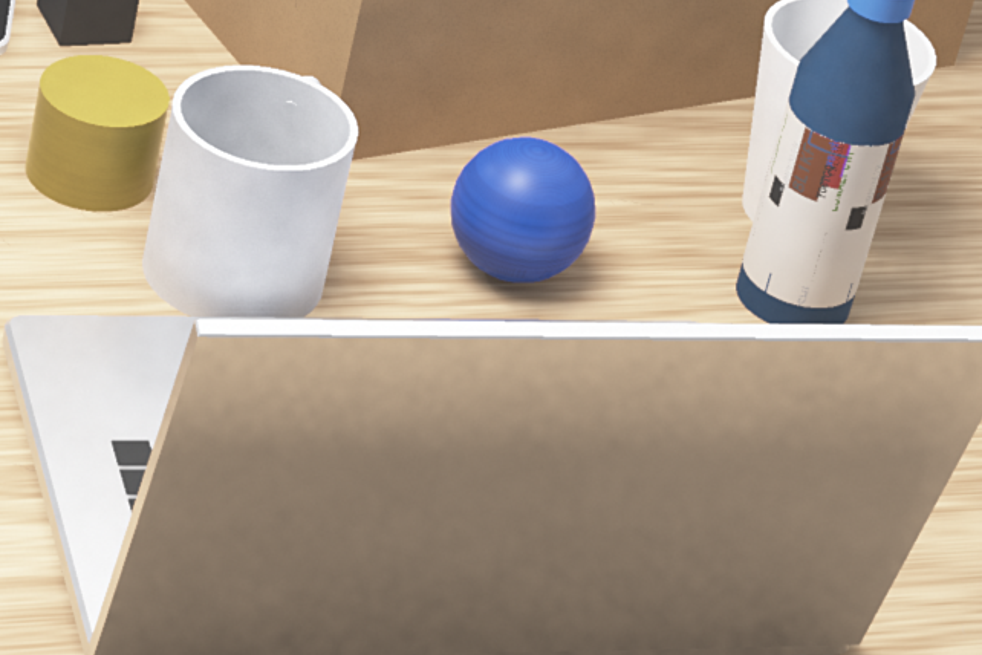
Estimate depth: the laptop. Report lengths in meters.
approx. 1.59 m
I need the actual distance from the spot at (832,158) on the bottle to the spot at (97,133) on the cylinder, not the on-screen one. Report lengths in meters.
approx. 0.33 m
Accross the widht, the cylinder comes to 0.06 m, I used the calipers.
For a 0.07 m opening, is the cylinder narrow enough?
yes
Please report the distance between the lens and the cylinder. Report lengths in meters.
approx. 1.93 m
